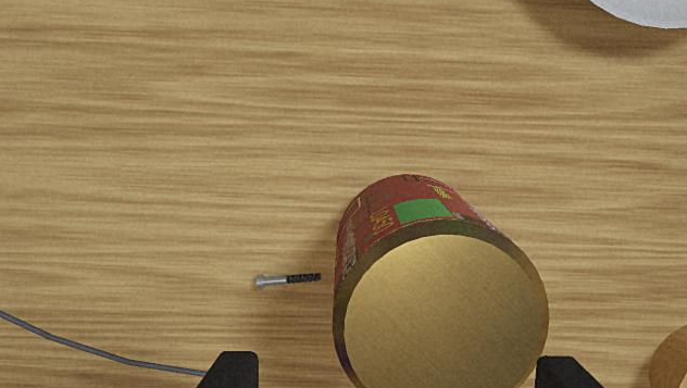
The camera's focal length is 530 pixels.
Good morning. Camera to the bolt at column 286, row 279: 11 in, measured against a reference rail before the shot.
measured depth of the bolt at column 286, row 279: 11 in
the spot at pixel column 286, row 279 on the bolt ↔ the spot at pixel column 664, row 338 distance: 8.4 in
